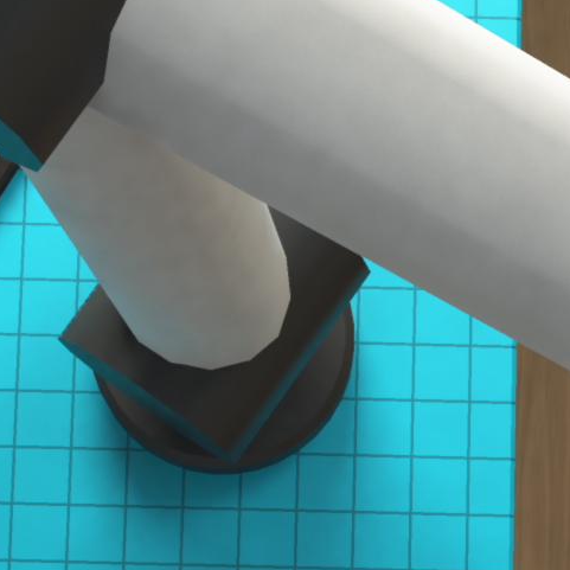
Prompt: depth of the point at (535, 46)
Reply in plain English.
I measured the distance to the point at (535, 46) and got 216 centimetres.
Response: Measured from the camera, the point at (535, 46) is 216 centimetres away.

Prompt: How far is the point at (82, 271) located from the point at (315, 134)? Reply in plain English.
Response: From the point at (82, 271) to the point at (315, 134) it is 57 centimetres.

